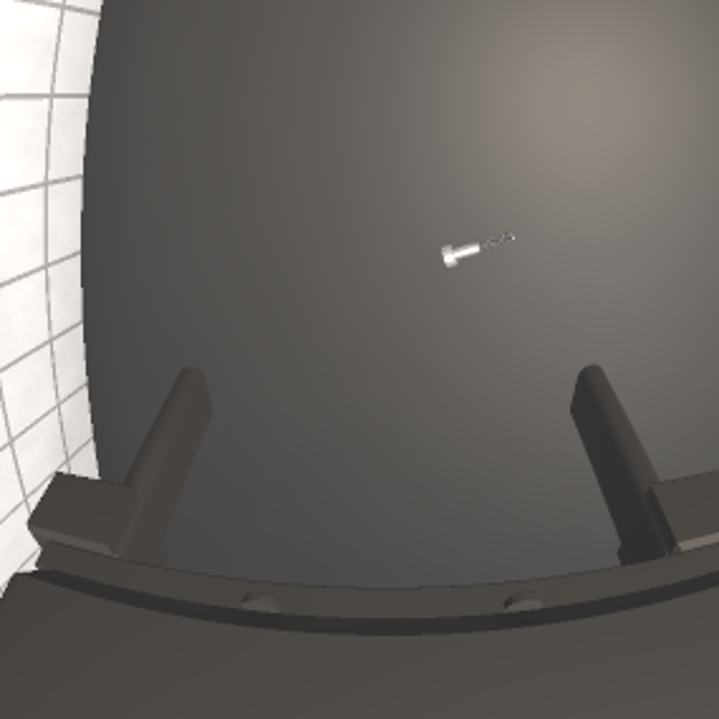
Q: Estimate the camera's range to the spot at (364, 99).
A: roughly 24.5 cm
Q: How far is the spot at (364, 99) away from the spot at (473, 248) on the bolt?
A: roughly 9.7 cm
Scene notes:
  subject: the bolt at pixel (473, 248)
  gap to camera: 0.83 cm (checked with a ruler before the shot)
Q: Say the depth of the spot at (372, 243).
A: roughly 28 cm
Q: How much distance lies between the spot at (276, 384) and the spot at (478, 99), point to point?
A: roughly 20.9 cm
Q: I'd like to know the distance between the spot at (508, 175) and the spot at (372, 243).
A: roughly 8.2 cm
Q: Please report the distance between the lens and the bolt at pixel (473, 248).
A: I think there's been a mix-up: it looks like 26.2 cm, not 0.83 cm.
